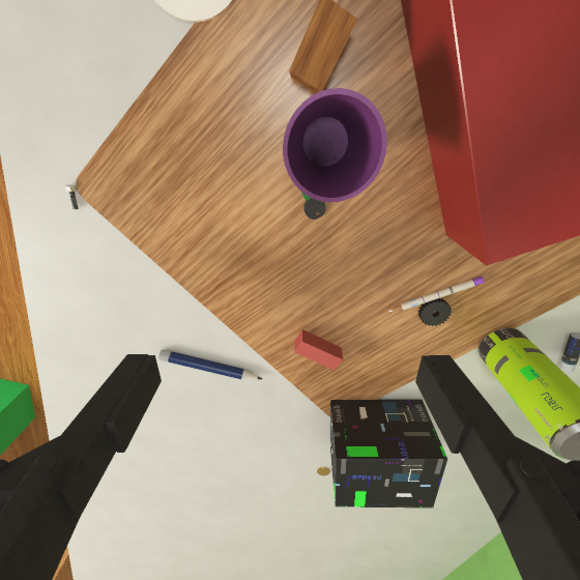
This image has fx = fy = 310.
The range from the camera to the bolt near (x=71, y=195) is 30.4 centimeters.
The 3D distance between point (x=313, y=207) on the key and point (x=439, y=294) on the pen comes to 16.9 centimeters.
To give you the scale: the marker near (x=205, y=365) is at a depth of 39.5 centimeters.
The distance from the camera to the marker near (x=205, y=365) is 39.5 centimeters.
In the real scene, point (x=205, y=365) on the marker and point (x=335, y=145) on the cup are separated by 29.7 centimeters, point to point.
